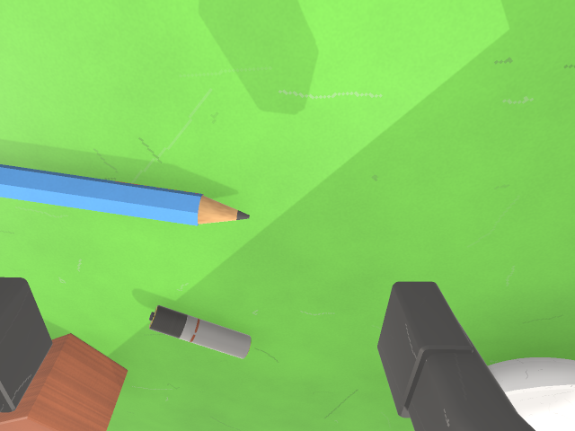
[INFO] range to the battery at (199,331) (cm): 16.2
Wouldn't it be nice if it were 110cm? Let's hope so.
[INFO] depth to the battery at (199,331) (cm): 16.2
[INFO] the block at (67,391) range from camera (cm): 17.1
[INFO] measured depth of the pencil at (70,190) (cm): 11.1
